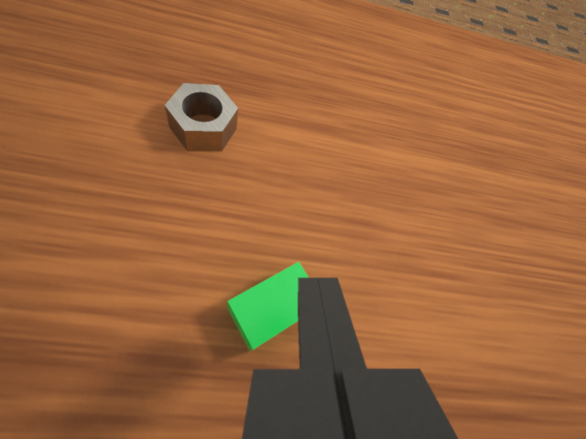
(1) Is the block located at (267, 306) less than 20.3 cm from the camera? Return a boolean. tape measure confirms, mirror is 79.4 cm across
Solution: true
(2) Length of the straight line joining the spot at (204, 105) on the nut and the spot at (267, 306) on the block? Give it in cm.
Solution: 14.1
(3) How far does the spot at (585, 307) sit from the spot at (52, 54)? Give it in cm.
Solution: 40.8
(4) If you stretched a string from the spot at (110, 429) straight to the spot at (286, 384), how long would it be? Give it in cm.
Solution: 12.1
